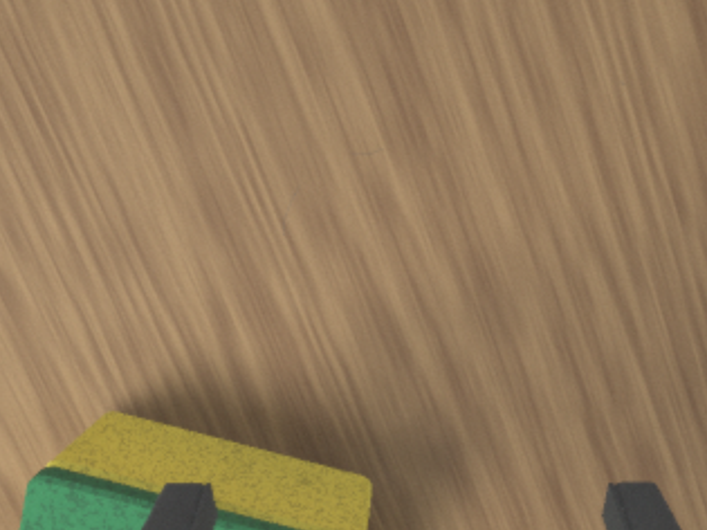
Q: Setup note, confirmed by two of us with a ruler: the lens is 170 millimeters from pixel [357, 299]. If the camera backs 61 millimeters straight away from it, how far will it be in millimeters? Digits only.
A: 231
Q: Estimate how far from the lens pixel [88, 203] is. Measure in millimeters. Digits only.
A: 171
